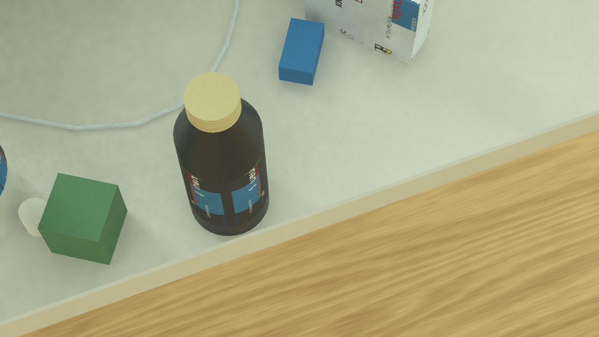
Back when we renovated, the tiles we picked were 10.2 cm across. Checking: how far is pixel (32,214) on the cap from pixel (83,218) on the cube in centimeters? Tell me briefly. Pixel (32,214) on the cap and pixel (83,218) on the cube are 4.2 centimetres apart.
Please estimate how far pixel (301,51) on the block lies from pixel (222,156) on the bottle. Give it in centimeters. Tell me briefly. Pixel (301,51) on the block and pixel (222,156) on the bottle are 15.3 centimetres apart.
